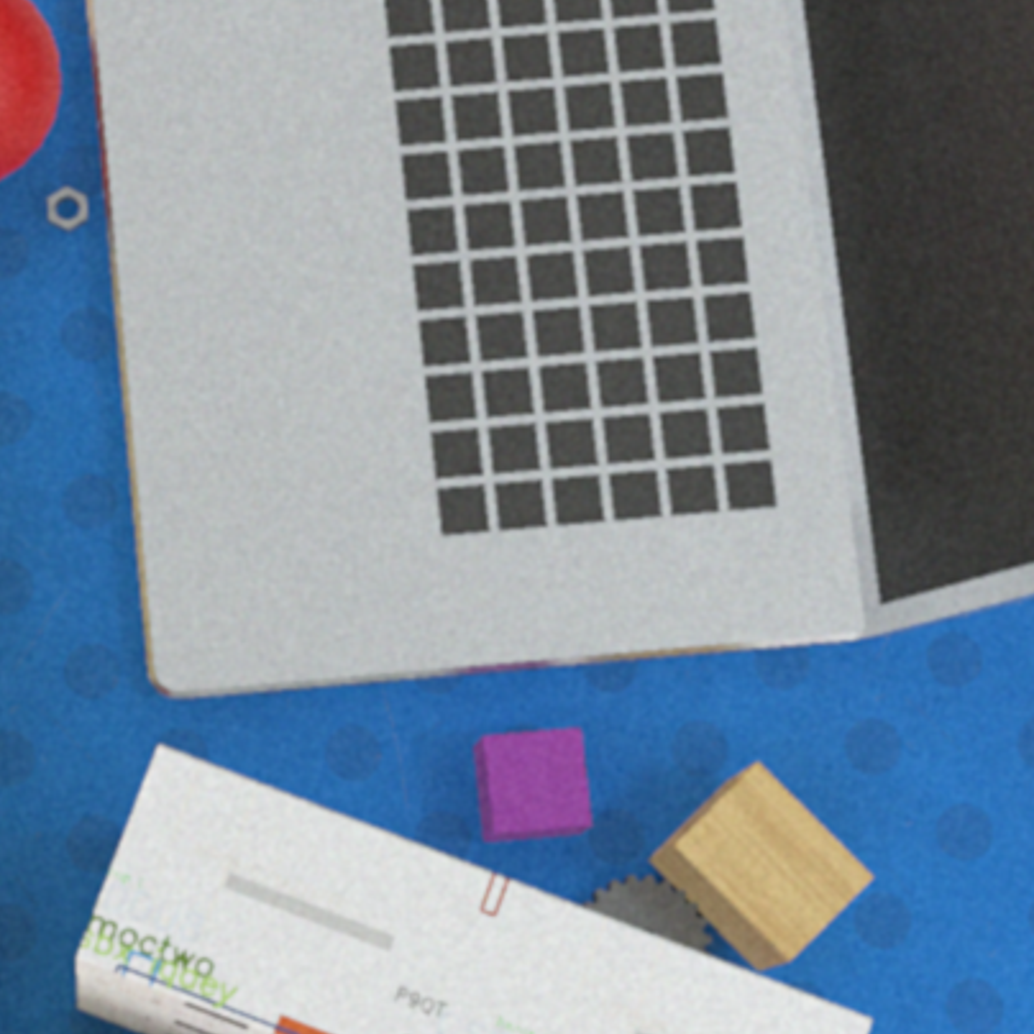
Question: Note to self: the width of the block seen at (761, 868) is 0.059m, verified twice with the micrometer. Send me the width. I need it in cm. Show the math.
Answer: Real size ≈ 5.9 cm (given)
No estimate is needed, so the answer is 5.9 cm.
